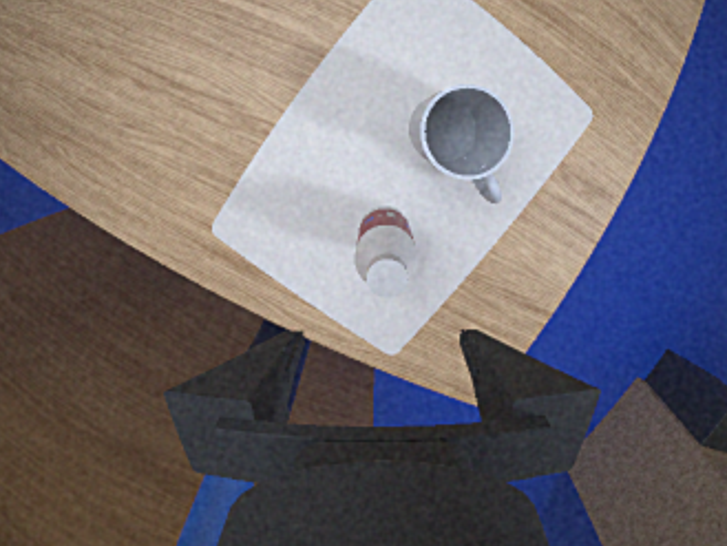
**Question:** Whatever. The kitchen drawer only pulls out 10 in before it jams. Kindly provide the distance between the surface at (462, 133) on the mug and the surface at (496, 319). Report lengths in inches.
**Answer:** Looks like 8.5 in.

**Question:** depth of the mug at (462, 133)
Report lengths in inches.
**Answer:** The depth is 14.2 in.

